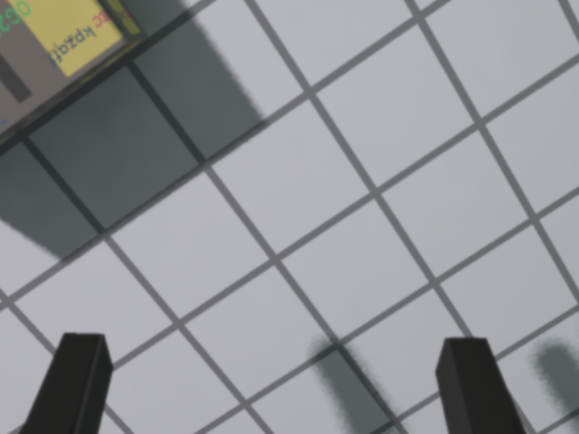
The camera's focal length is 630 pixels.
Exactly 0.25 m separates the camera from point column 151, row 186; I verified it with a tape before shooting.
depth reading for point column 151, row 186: 0.25 m
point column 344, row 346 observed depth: 0.284 m
